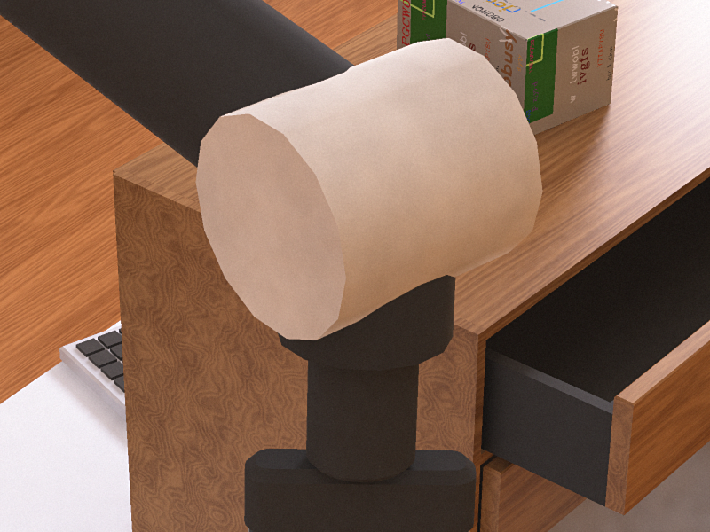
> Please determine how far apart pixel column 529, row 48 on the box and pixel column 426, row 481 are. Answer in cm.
40.2 centimetres.
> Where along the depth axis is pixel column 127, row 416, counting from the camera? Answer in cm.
148 centimetres.
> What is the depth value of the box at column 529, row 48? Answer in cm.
139.4 centimetres.
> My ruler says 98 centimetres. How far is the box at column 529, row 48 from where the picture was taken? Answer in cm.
98 centimetres.
